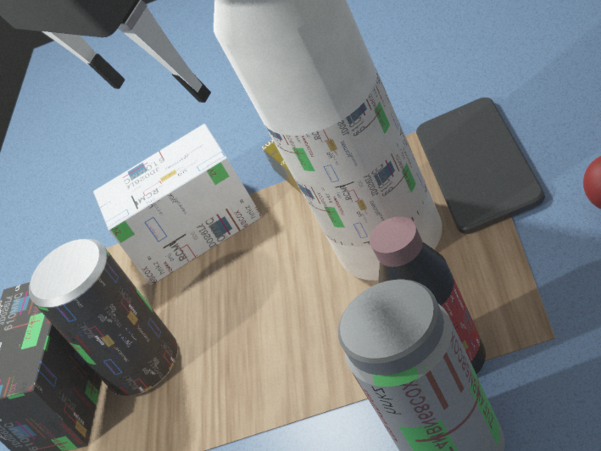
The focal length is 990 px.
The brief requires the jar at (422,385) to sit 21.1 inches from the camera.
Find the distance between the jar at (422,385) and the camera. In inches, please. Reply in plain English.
The depth of the jar at (422,385) is 21.2 inches.
